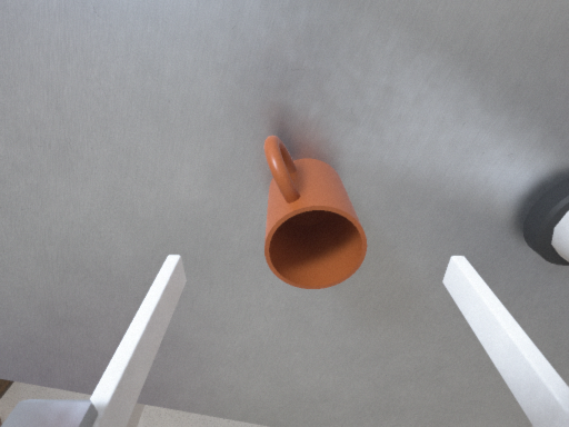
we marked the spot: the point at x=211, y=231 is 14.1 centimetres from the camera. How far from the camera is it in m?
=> 0.141 m.
